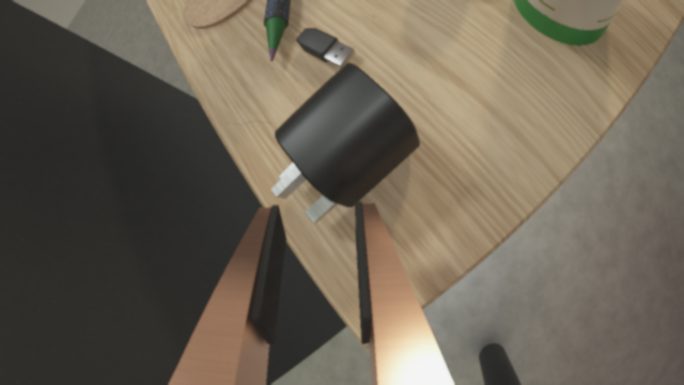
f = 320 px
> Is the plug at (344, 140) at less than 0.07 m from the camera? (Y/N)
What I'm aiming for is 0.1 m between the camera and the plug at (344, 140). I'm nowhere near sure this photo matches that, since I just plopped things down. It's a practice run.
N
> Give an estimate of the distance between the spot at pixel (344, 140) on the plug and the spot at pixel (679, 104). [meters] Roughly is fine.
It's about 1.45 m.
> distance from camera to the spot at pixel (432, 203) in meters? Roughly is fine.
Approximately 0.14 m.
